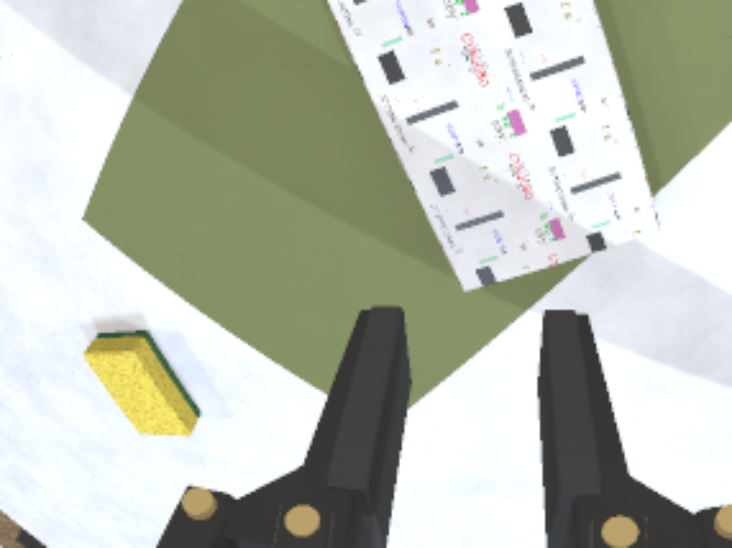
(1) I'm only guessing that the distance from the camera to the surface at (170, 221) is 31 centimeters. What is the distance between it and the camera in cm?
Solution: 35
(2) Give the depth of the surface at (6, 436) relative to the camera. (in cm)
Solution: 62
